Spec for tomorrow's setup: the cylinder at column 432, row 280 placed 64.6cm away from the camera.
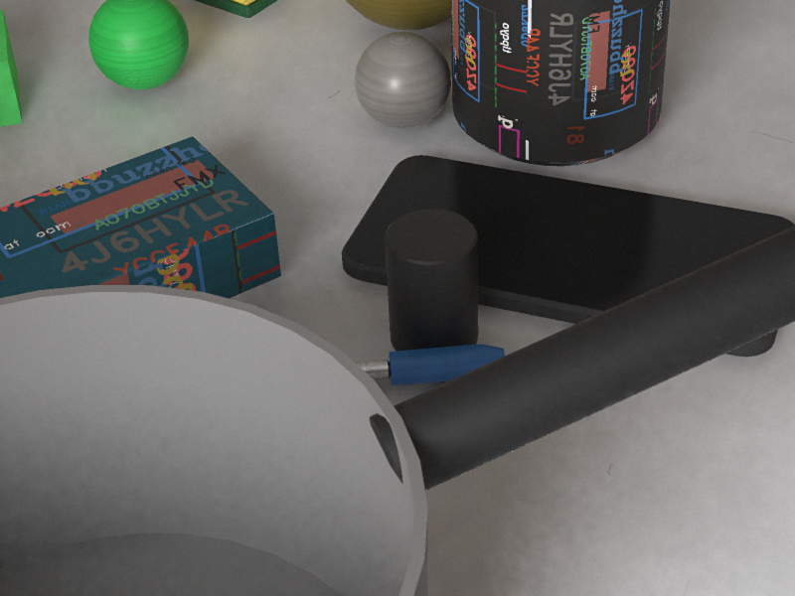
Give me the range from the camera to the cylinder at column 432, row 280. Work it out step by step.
True size ~ 3.0 cm
Opposite edges: (387, 281), (477, 276)
Size in the image = sqrt((477 - 387)**2 + (281 - 276)**2) = 90 px
Focal length ~ 1500 px
Depth = focal length * true size / size in the image = 1500 * 3.0 / 90 = 50.0 cm
